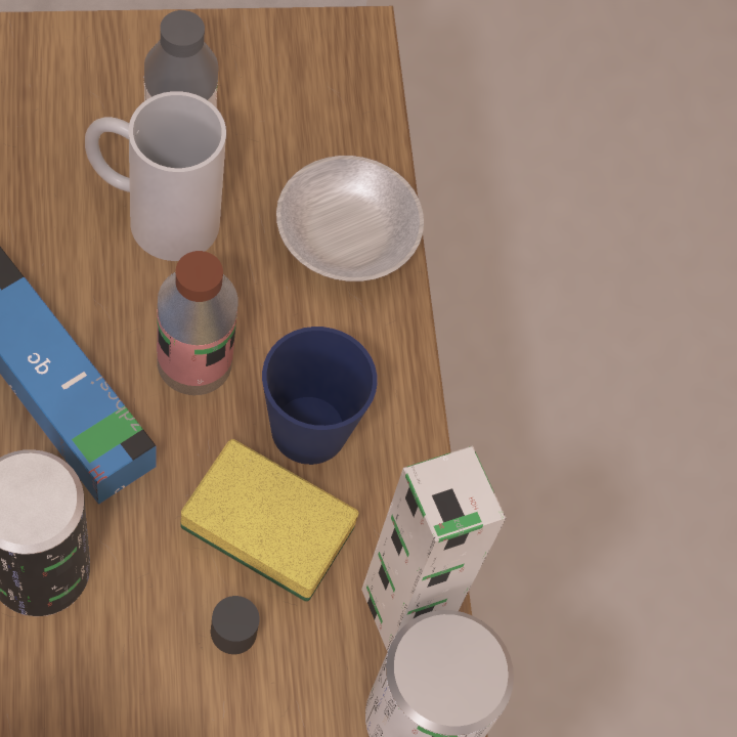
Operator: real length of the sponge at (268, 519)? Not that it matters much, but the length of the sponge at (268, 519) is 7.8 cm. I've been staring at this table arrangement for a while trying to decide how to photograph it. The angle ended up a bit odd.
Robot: Along its longest axis, the sponge at (268, 519) measures 7.8 cm.
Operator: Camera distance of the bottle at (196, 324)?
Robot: The z-distance from the camera to the bottle at (196, 324) is 82.3 cm.
